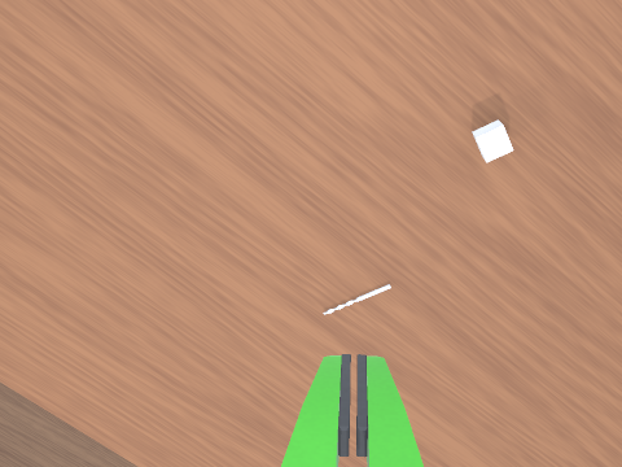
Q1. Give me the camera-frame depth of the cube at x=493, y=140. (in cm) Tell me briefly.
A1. It's roughly 38.1 centimetres from the lens.

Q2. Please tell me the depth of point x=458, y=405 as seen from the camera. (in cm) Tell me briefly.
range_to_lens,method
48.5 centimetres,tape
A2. The camera is 48.5 centimetres from point x=458, y=405.

